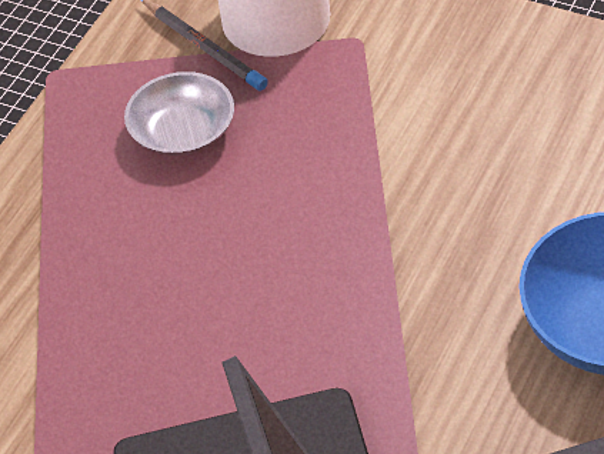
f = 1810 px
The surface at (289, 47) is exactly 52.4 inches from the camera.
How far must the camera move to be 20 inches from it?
32.4 inches.
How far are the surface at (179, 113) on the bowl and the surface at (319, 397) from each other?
~10.8 inches.
